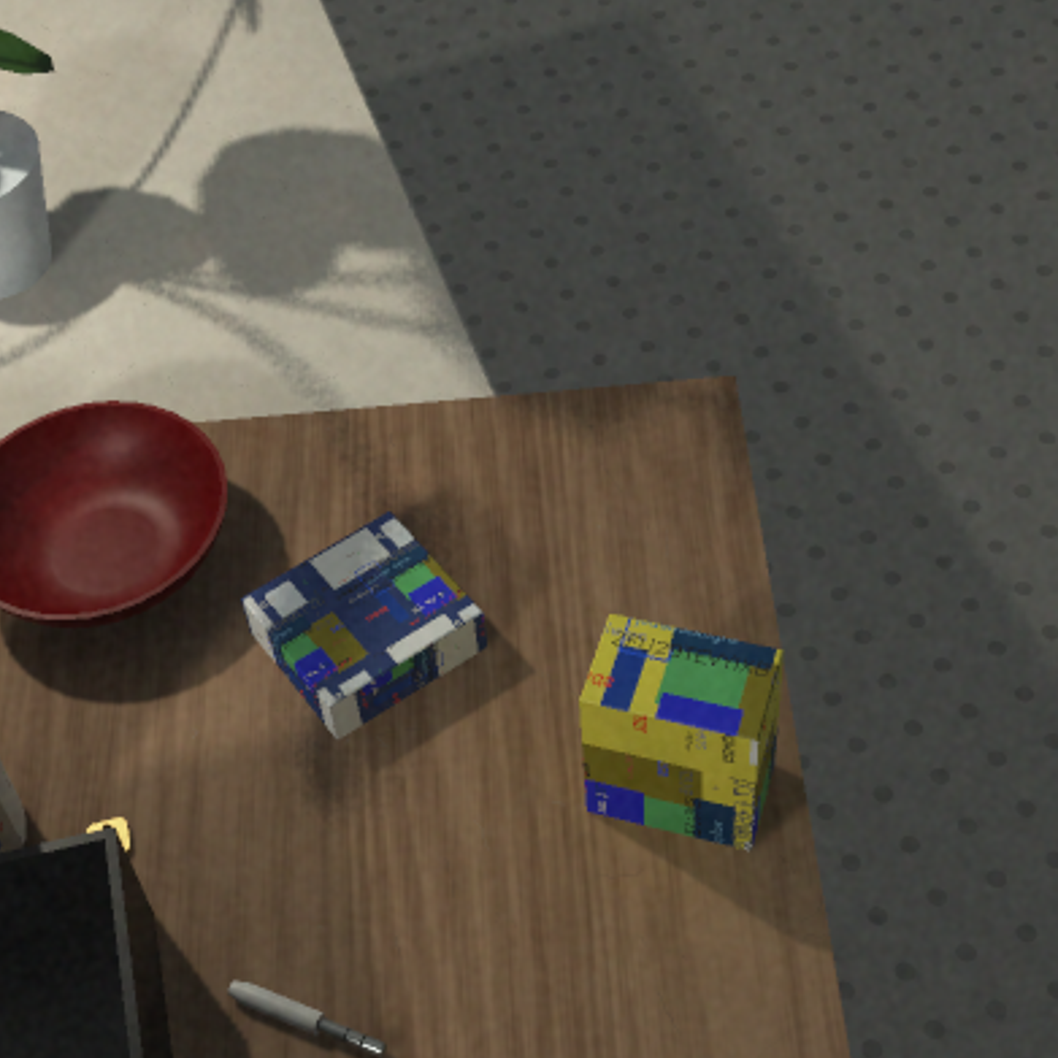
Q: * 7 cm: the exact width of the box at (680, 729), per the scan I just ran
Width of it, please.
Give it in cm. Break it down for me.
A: True size = 7.0 cm (as stated)
So the width is 7.0 cm.
